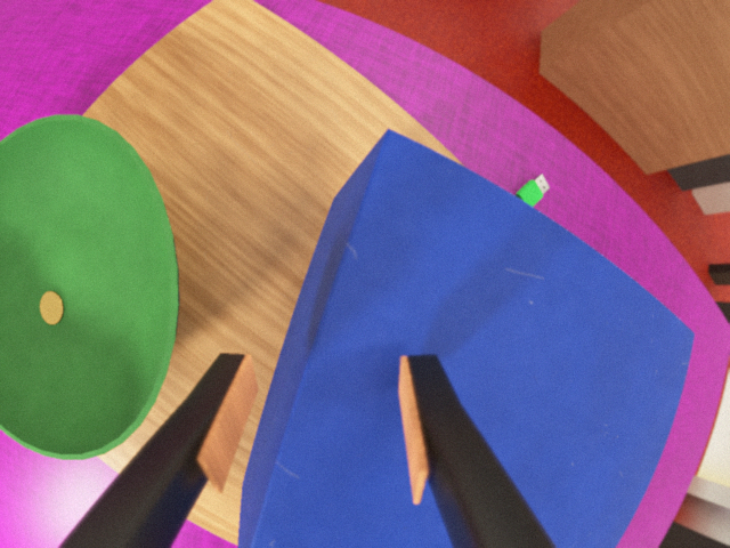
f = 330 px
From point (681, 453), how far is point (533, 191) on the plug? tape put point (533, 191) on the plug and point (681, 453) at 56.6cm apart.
56.6cm.

